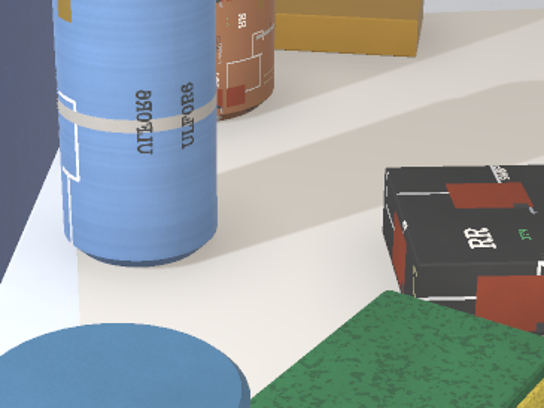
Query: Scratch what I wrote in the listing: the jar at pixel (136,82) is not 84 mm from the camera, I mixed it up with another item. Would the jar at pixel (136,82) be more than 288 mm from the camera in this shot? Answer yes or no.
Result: Yes.
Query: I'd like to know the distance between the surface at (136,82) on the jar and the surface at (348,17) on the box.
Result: About 300 mm.
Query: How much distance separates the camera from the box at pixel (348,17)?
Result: About 847 mm.
